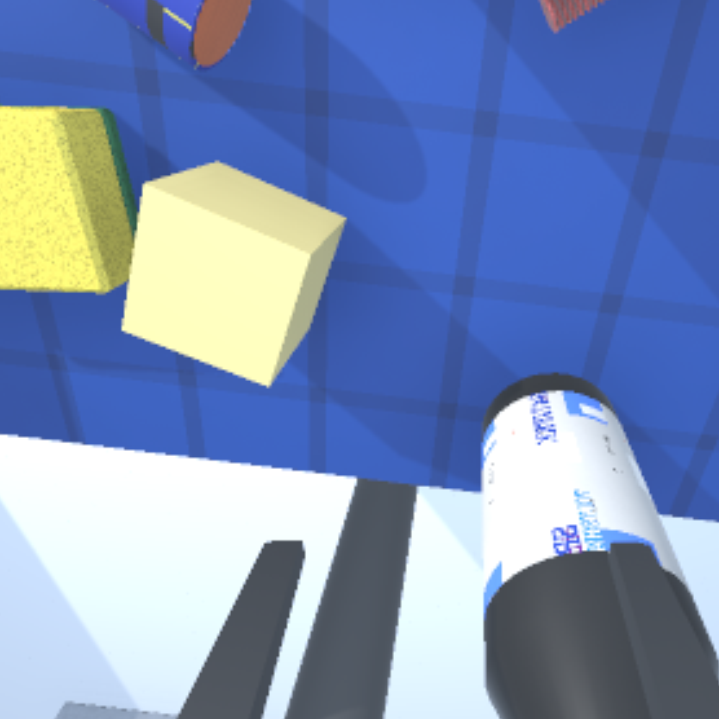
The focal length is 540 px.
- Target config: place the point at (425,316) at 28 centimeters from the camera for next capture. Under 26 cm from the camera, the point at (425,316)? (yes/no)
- Yes
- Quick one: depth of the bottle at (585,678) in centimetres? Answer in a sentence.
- The depth of the bottle at (585,678) is 10.6 cm.
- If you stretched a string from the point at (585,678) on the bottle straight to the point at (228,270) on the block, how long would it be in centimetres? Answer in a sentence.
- As the crow flies, the point at (585,678) on the bottle to the point at (228,270) on the block is 14 cm.
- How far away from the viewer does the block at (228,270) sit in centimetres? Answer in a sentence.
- The depth of the block at (228,270) is 16.7 cm.
